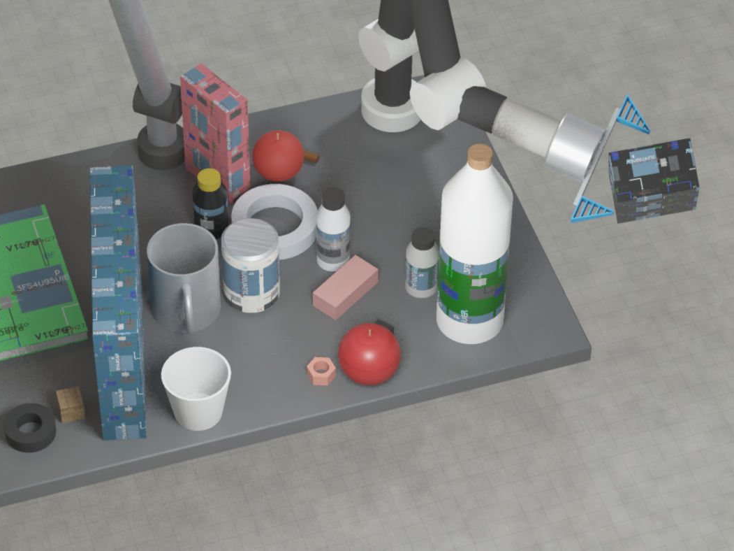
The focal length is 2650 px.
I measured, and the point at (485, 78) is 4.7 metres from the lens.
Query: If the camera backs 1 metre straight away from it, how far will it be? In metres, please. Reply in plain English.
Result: That comes to 5.7 metres.
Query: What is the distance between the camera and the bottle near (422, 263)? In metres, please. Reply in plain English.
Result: It's 3.41 metres away.
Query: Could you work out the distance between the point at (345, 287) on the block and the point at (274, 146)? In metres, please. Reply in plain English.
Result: I get 0.24 metres.
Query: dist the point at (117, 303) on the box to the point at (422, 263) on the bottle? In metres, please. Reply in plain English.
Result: 0.44 metres
